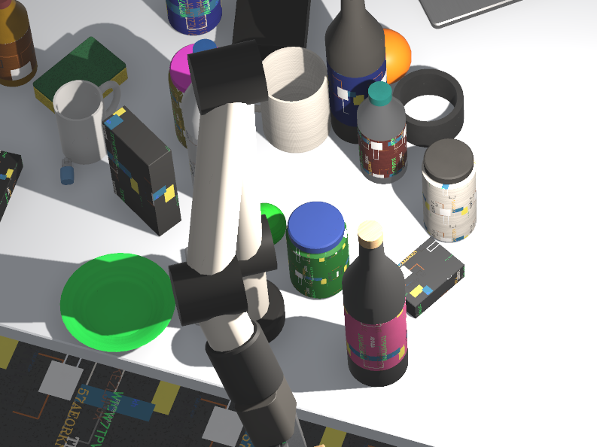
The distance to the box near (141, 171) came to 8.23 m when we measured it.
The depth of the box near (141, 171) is 8.23 m.
